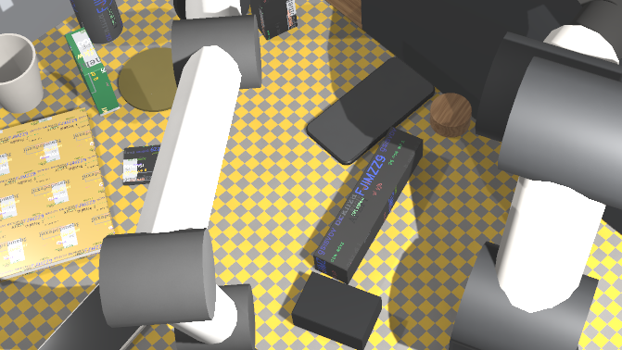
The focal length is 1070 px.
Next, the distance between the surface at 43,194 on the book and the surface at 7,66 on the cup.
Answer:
191 mm
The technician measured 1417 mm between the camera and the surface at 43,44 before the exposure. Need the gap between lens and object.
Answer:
1417 mm
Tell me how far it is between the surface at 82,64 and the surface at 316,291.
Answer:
396 mm
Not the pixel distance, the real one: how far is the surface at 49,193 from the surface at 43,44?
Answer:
236 mm
